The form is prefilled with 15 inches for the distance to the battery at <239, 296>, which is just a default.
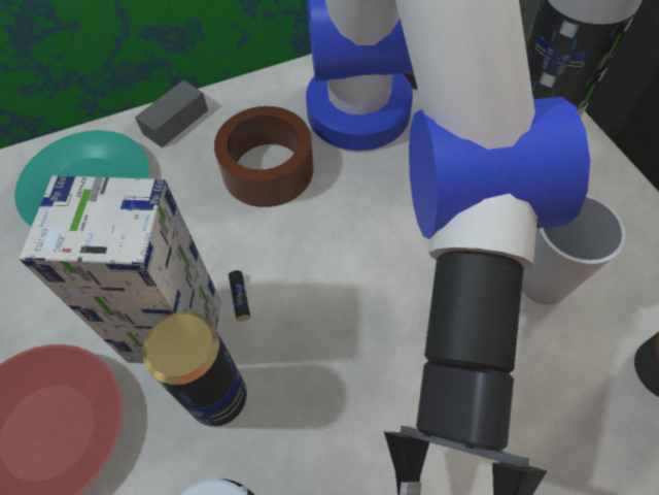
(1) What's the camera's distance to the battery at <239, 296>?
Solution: Somewhere near 20.7 inches.
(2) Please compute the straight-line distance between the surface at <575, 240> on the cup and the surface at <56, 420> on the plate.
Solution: It comes to 19.6 inches.
